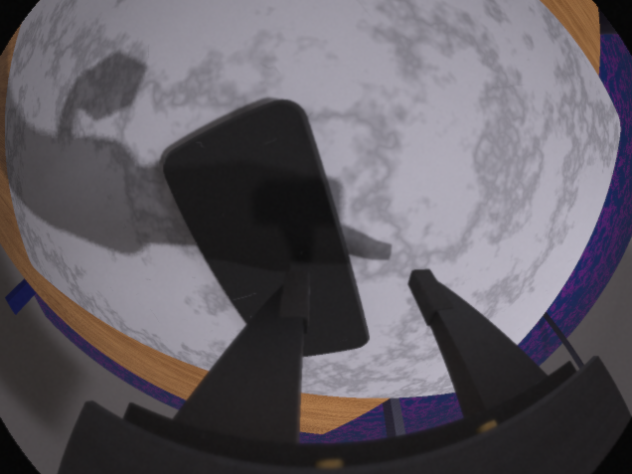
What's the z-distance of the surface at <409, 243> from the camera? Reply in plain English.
It's 10.4 cm away.
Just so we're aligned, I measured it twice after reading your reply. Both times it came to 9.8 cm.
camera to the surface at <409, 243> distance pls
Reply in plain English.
The camera is 9.8 cm from the surface at <409, 243>.
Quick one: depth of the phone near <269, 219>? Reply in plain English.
Depth: 8.6 cm.
